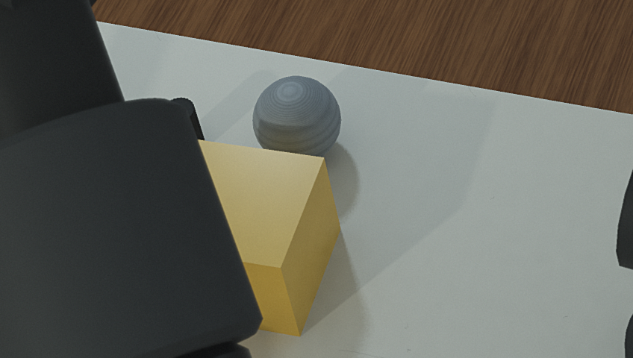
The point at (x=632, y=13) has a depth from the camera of 174.8 cm.
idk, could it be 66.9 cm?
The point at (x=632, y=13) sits 174.8 cm from the camera.
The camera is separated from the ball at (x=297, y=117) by 82.3 cm.
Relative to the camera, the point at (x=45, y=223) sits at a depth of 45.3 cm.
